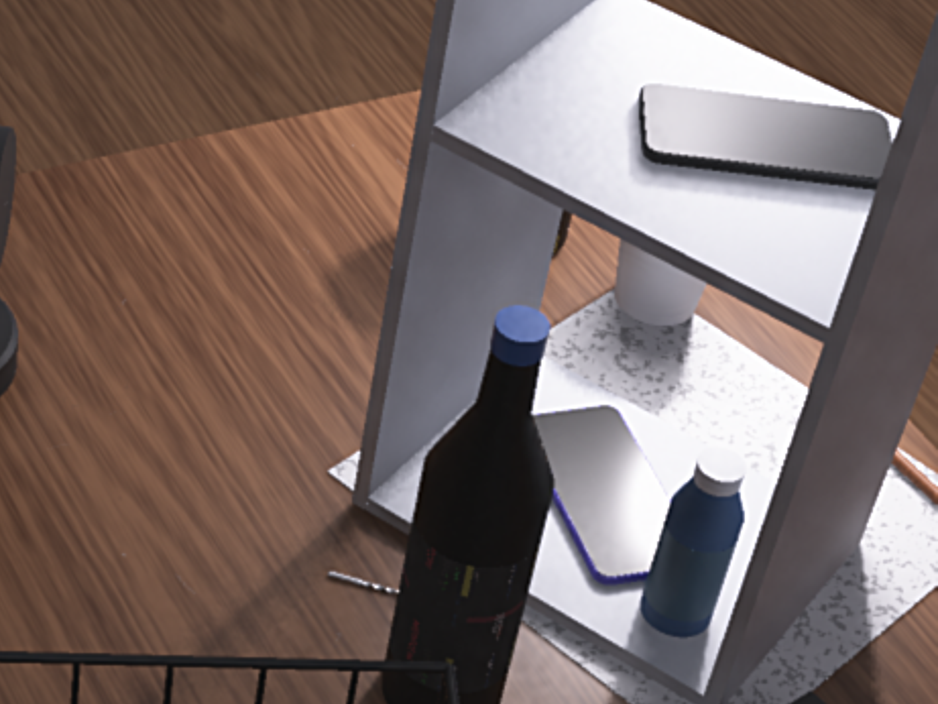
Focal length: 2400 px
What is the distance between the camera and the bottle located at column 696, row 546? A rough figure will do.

147 centimetres from the camera.

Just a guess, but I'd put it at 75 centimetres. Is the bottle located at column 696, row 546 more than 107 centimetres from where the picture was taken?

yes

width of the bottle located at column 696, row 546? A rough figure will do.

I'd say 5 centimetres.

